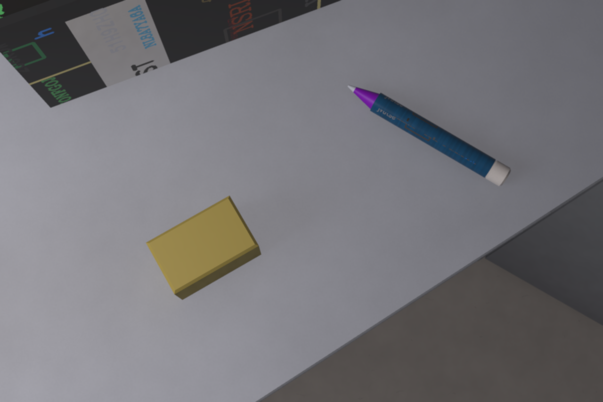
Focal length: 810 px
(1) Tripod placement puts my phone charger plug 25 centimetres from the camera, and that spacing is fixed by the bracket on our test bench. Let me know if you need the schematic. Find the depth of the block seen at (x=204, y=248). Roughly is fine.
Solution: I'd say 38 centimetres.
